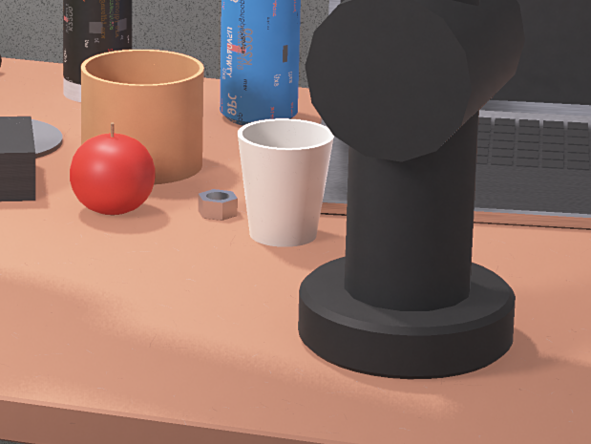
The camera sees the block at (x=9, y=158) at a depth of 188 centimetres.
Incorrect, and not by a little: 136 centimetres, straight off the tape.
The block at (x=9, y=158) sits 136 centimetres from the camera.
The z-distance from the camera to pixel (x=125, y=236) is 132 centimetres.
